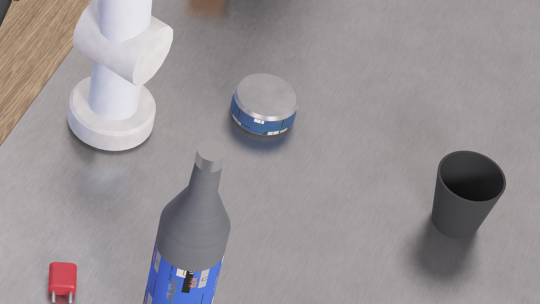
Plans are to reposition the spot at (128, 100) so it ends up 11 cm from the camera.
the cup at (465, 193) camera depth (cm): 218
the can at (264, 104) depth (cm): 221
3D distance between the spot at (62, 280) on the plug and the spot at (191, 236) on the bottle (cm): 23
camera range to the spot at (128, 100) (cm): 212
